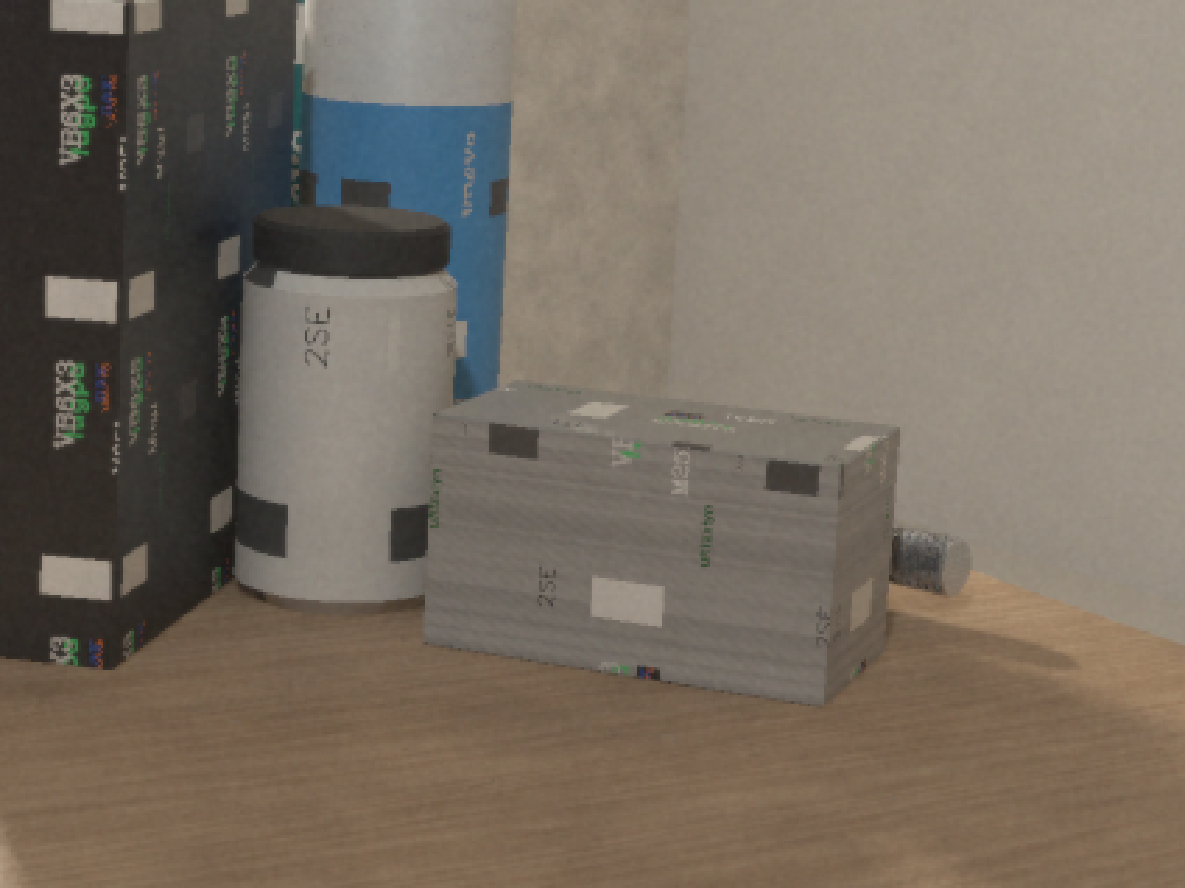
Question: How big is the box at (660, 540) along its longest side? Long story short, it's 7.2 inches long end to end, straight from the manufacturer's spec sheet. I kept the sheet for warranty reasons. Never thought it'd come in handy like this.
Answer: 7.2 inches.

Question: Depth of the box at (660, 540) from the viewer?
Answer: 45.7 inches.

